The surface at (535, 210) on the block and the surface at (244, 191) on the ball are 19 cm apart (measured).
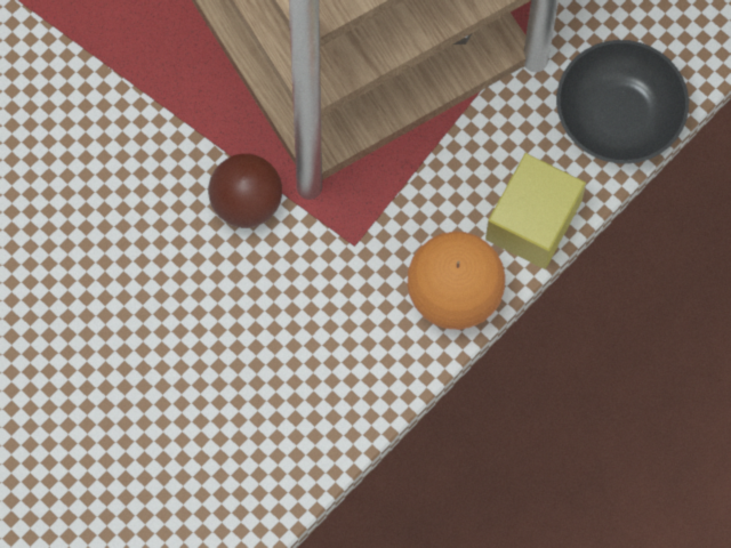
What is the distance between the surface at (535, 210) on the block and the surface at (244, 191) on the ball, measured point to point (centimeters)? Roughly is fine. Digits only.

19

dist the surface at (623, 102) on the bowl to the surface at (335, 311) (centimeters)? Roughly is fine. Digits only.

24

